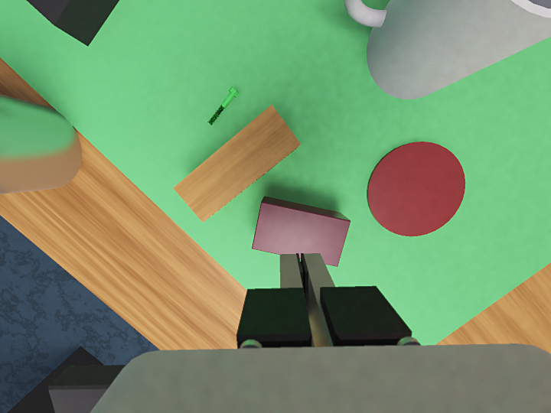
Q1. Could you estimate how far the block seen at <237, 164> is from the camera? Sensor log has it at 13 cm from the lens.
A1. 13 cm

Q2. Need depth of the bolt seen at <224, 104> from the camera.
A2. 14.6 cm

